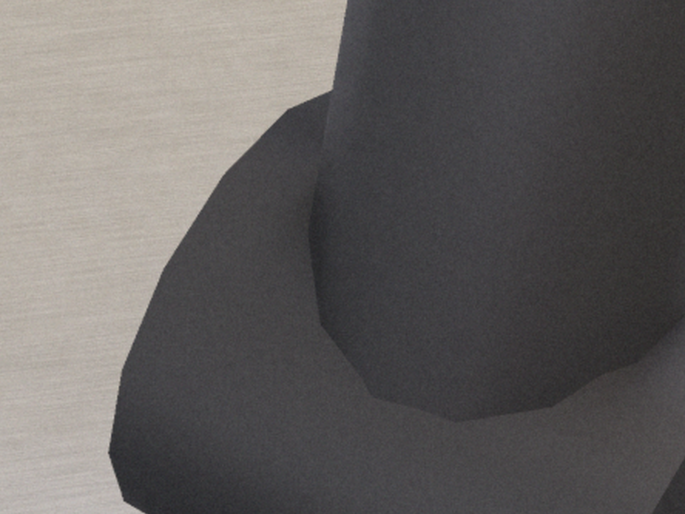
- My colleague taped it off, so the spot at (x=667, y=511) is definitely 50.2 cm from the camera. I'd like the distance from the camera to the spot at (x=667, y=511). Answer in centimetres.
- 50.2 cm
